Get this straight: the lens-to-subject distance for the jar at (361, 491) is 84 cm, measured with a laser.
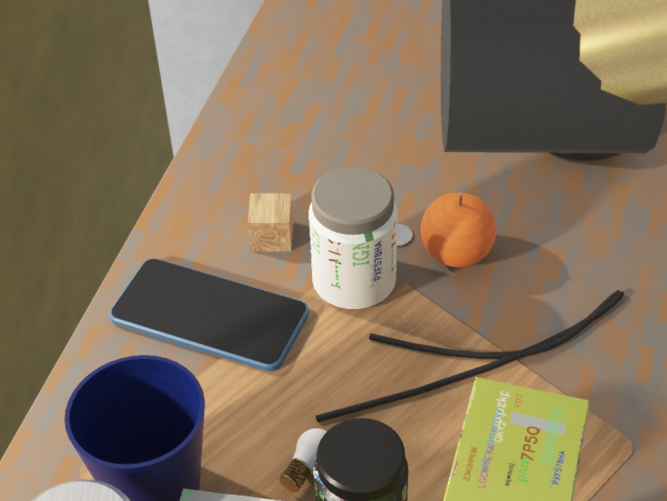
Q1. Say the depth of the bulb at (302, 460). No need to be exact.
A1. Approx. 95 cm.

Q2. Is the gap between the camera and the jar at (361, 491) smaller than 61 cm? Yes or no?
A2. No.

